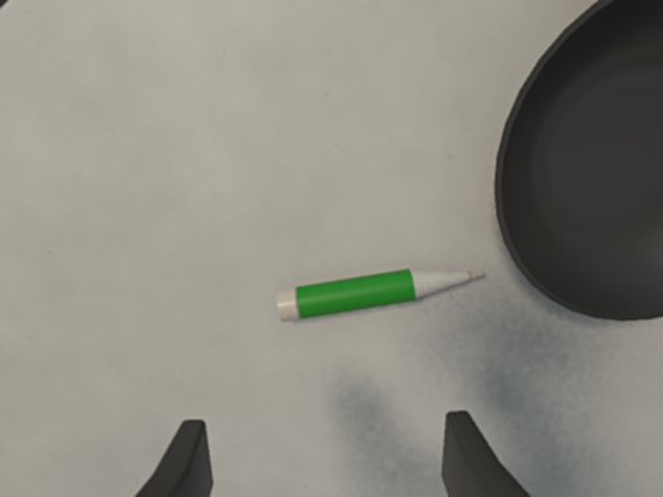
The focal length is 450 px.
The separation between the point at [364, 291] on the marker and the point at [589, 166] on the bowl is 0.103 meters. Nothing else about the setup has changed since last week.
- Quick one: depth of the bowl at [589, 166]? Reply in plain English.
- It's 0.18 meters away.
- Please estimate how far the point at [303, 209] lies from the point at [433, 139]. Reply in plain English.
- Straight line: 0.058 meters.
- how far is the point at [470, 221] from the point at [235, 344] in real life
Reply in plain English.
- I get 0.117 meters.
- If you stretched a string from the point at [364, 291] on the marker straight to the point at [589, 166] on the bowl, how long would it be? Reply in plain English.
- Straight line: 0.103 meters.
